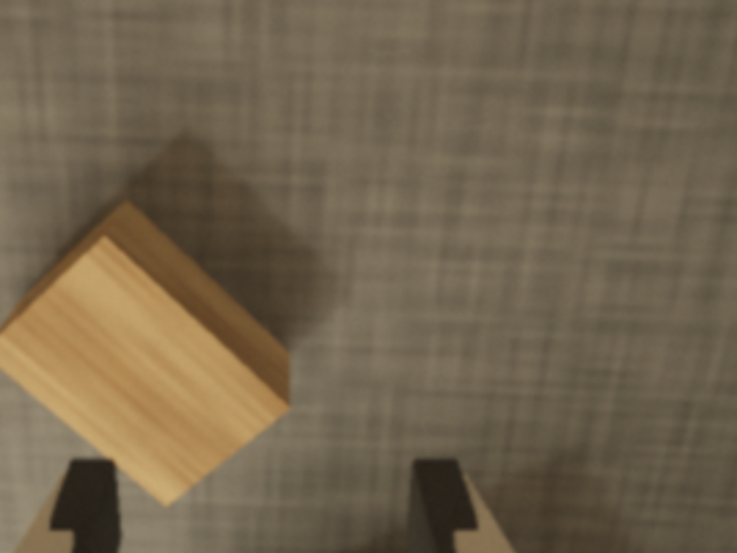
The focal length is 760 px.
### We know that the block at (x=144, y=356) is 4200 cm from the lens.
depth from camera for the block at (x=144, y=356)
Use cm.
4200 cm can't be right. It looks like about 20 cm.

